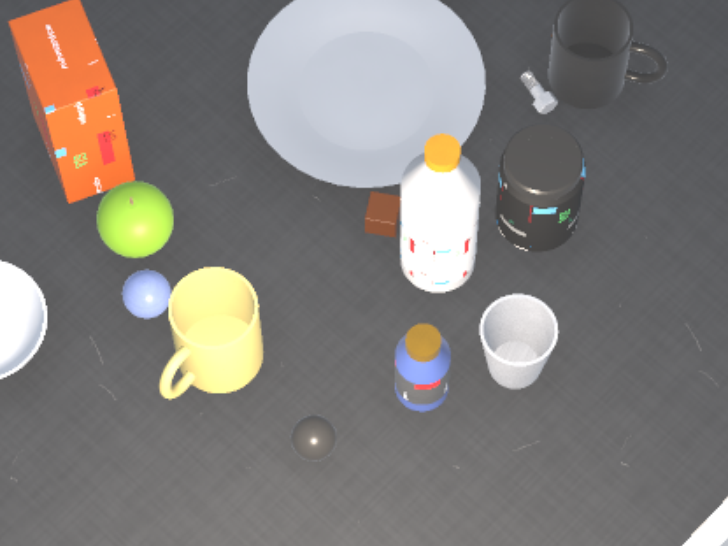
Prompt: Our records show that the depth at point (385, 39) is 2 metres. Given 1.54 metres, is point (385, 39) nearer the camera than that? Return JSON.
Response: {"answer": false}

